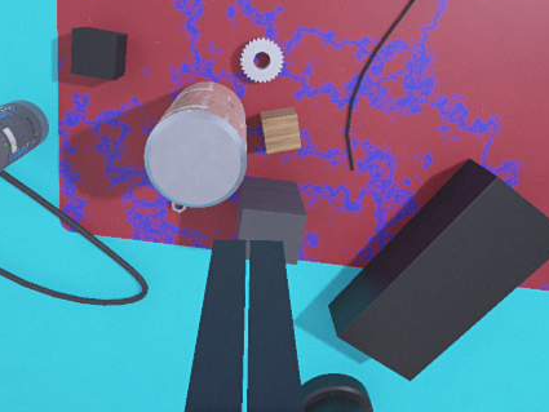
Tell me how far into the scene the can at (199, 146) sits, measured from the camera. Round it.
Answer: About 27 cm.
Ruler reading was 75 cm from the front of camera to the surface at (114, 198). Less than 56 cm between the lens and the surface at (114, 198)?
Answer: No
